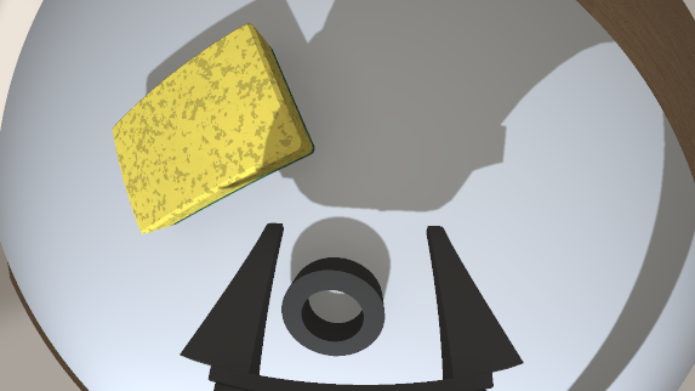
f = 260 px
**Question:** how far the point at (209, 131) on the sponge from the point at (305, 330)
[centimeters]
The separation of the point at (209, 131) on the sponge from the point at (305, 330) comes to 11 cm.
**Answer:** 11 cm

